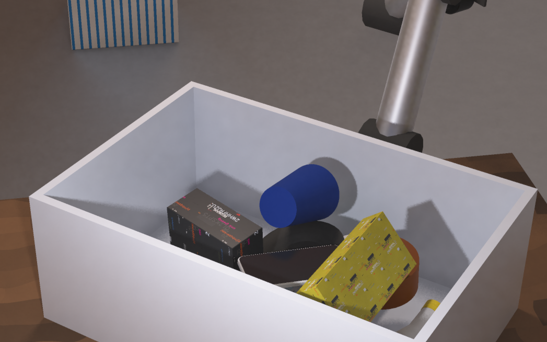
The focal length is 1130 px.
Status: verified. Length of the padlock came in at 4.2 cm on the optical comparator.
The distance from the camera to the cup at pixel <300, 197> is 161 cm.
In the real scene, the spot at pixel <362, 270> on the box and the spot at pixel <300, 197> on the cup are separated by 17 cm, point to point.
